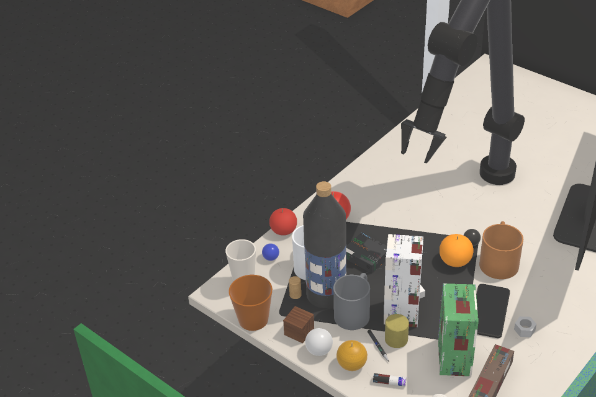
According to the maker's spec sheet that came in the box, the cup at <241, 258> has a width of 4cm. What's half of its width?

2cm

